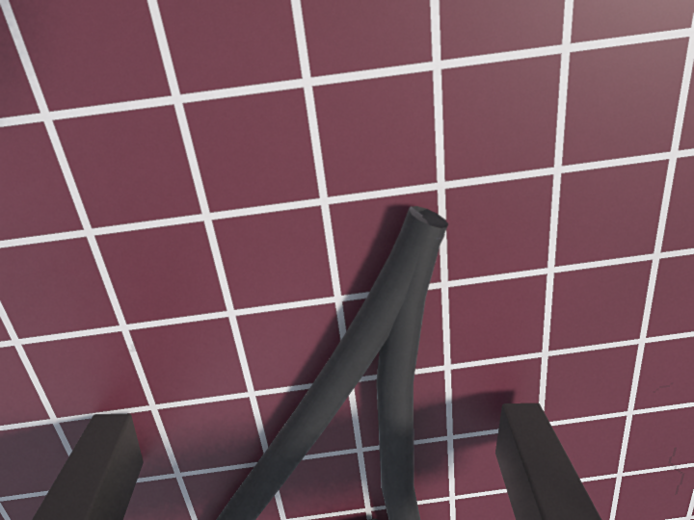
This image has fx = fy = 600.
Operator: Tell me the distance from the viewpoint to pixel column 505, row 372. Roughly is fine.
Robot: Approximately 4 inches
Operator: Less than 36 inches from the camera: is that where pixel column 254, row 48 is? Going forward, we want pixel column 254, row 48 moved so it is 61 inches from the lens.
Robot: Yes
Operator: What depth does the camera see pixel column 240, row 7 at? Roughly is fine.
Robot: Approximately 3 inches
